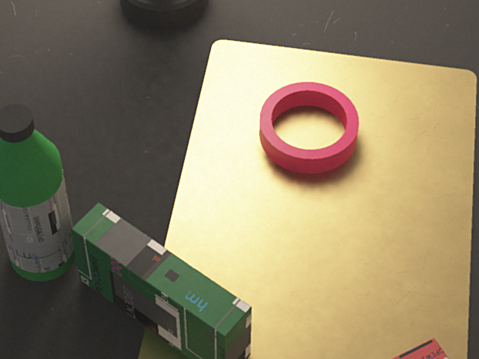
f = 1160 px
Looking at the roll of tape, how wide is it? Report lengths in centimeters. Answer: Around 9.9 cm, I'd say.
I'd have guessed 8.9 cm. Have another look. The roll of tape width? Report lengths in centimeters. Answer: Something like 9.9 cm.
